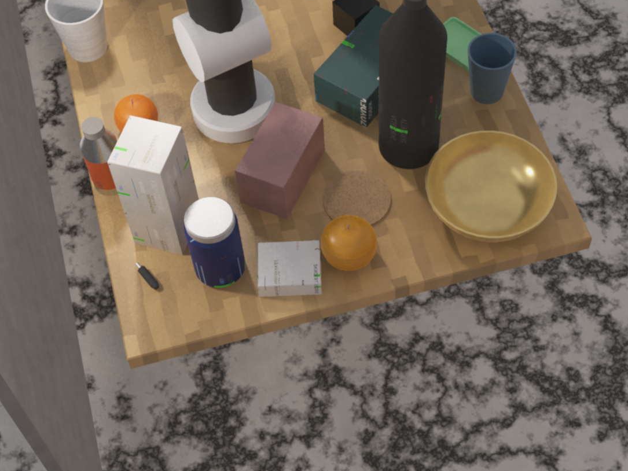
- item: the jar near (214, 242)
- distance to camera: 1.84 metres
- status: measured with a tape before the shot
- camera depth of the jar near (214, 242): 1.84 metres
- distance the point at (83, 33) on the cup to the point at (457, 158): 0.75 metres
